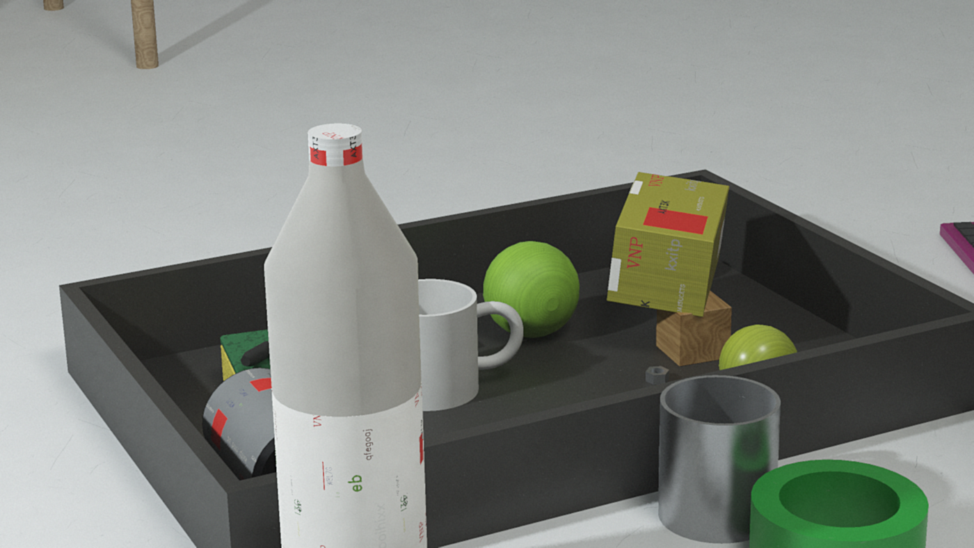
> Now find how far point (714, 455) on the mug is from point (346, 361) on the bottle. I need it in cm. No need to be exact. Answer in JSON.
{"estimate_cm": 29}
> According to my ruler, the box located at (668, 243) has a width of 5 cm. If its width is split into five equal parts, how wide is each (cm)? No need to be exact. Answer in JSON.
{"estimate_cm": 1}
